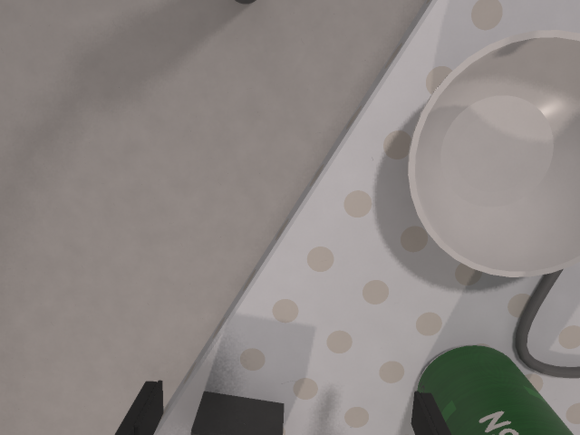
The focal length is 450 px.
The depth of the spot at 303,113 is 1.16m.
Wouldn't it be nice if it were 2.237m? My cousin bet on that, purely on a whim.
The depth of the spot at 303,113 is 1.16m.
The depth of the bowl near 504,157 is 0.247m.
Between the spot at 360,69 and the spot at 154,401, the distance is 1.093m.
